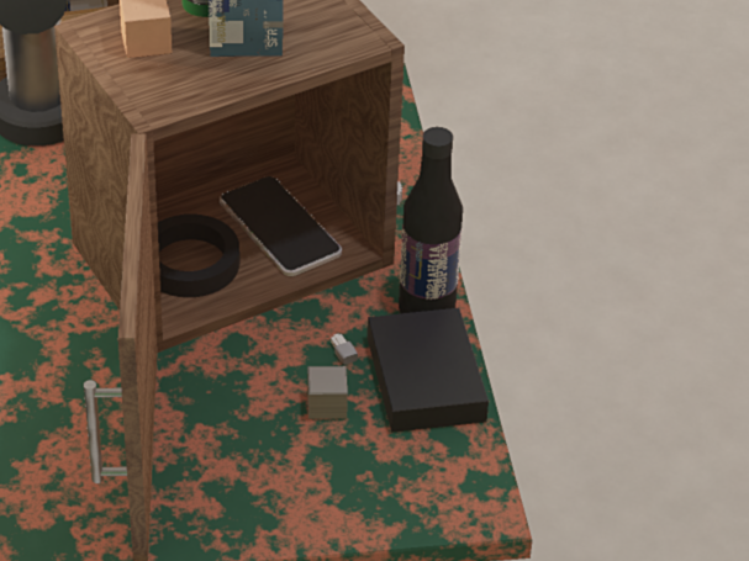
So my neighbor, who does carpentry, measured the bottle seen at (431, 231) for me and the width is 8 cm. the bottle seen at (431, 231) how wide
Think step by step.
Physical size ≈ 8.0 cm (your figure)
Answer: 8.0 cm
